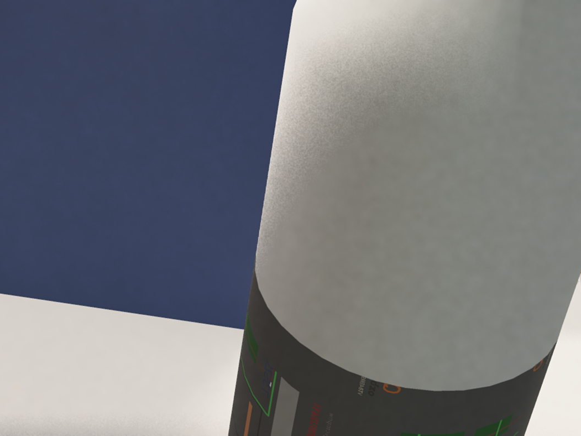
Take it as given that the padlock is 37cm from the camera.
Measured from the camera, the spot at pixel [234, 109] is 50.4cm away.
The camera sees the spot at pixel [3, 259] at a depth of 55.7cm.
